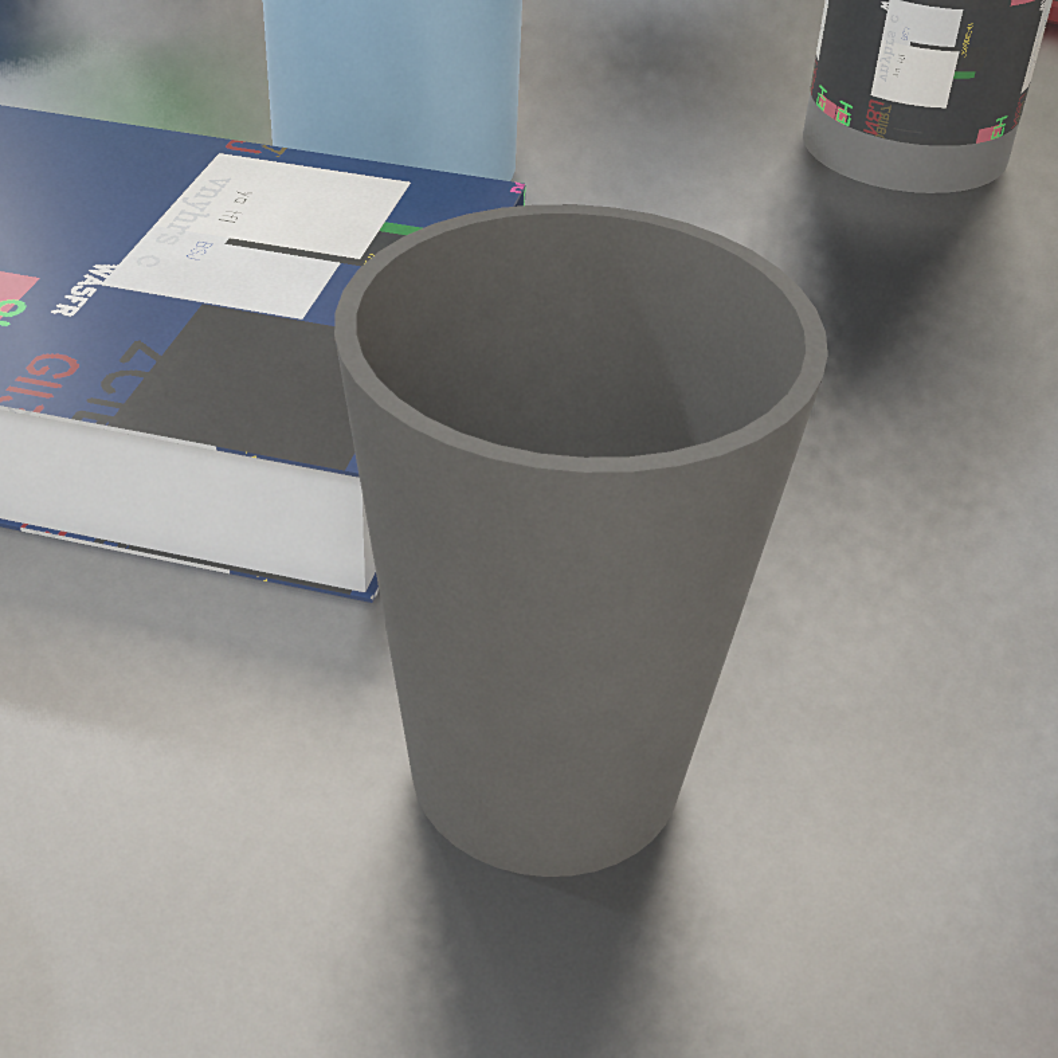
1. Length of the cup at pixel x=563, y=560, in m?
Maybe 0.105 m.
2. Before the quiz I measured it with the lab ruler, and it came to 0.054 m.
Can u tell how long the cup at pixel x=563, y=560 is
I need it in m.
According to the information above, 0.054 m.
